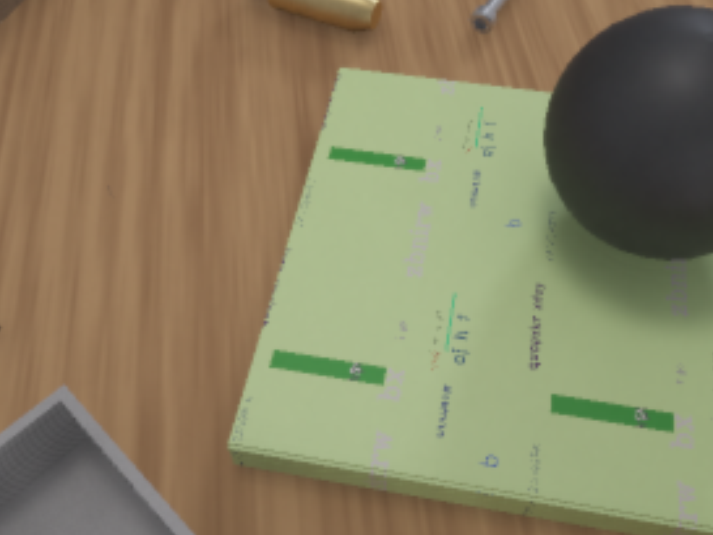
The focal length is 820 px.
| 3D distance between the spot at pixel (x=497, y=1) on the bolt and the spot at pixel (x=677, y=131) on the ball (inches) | 5.4 |
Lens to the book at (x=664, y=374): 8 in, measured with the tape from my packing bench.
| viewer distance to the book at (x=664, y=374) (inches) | 8 |
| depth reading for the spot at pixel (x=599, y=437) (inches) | 7.7 |
